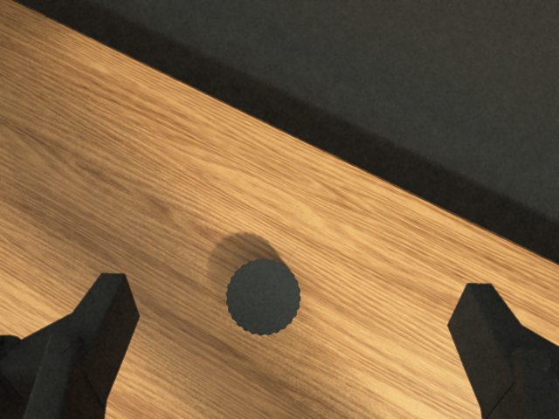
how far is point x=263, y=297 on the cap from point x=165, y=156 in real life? About 5.2 in, straight-line.
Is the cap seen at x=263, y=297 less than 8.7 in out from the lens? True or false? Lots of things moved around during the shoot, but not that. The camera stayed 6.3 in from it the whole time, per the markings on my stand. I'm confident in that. true
